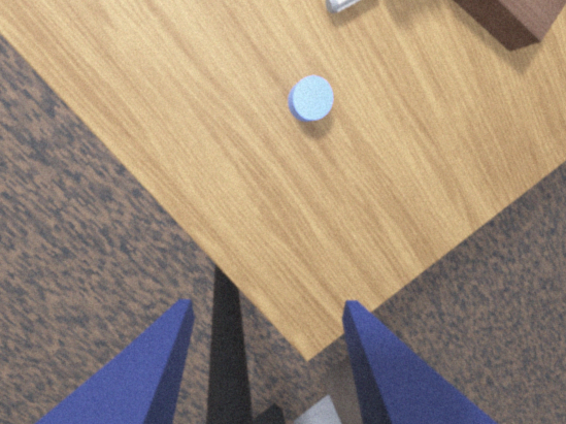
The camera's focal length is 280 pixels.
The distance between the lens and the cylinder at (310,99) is 11.1 inches.
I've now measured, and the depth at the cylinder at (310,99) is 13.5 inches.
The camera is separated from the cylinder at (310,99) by 13.5 inches.
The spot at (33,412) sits 57.7 inches from the camera.
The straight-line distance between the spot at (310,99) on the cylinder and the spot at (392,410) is 12.7 inches.
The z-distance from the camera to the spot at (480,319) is 77.8 inches.
